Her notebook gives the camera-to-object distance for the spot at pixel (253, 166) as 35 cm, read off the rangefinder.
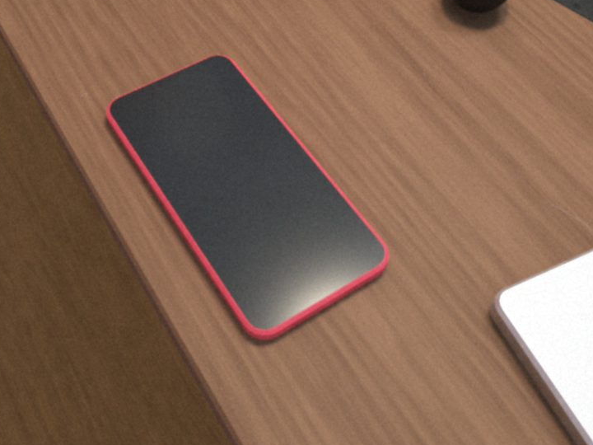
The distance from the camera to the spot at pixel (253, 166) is 35 cm.
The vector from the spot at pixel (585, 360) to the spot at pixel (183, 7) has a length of 29.7 cm.
